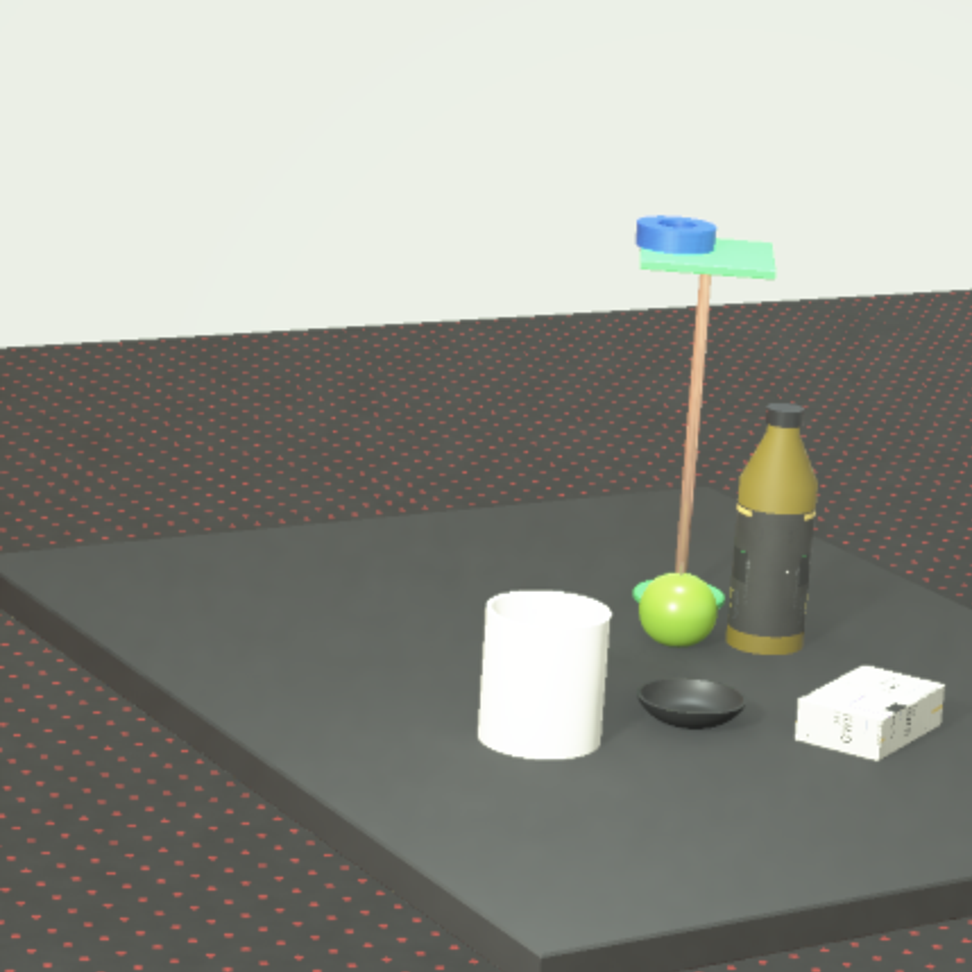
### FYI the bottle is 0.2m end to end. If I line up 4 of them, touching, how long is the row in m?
0.8m.

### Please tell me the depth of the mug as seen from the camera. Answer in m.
Approximately 2.44m.

